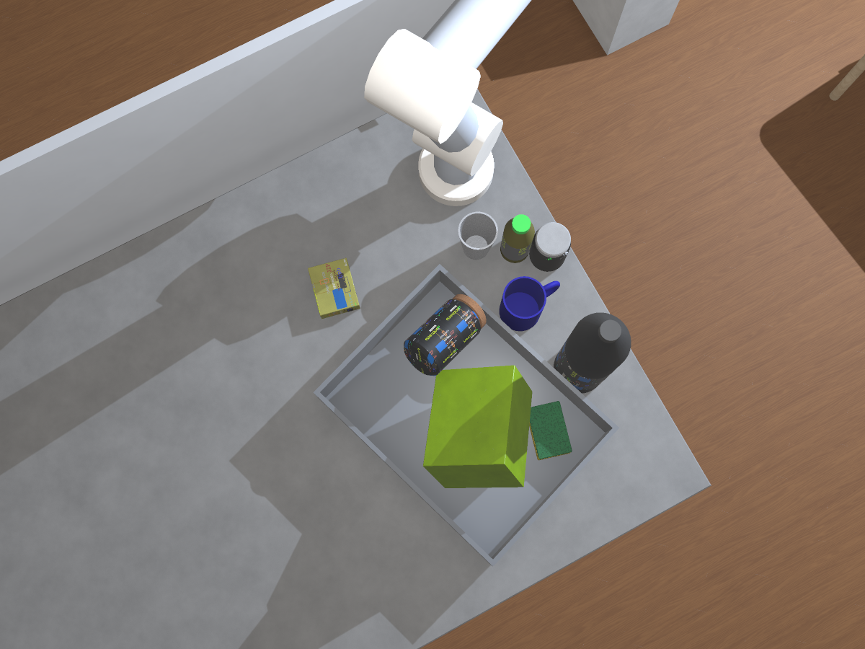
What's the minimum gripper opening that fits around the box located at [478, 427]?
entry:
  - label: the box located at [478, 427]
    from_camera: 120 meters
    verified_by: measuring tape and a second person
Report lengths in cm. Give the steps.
120 meters can't be right, so I'll go by the picture.
Distance ≈ 151.8 cm
Opposite edges: (430, 422), (528, 430)
Size in the image = sqrt((528 - 430)^2 + (430 - 422)^2) = 98 px
Focal length ≈ 960 px
Physical size = distance * size in the image / focal length = 151.8 * 98 / 960 = 15.5 cm
